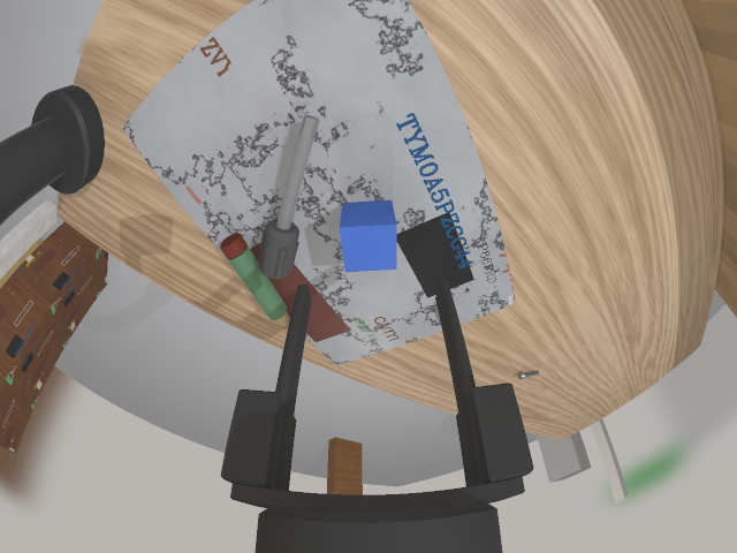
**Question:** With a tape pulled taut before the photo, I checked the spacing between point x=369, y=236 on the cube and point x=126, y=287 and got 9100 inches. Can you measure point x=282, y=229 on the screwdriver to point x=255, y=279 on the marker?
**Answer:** around 2 inches

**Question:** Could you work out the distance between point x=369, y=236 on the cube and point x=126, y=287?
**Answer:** I think there's been a mix-up: it looks like 72.6 inches, not 9100 inches.

